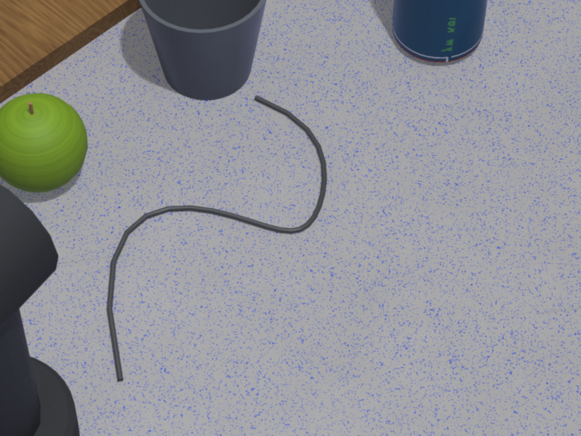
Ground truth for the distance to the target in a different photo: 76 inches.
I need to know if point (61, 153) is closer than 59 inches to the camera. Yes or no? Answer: yes
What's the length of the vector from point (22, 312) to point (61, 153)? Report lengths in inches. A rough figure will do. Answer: 4 inches
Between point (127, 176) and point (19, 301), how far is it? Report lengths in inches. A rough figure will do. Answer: 11 inches
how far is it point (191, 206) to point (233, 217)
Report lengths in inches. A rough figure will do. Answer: 1 inch
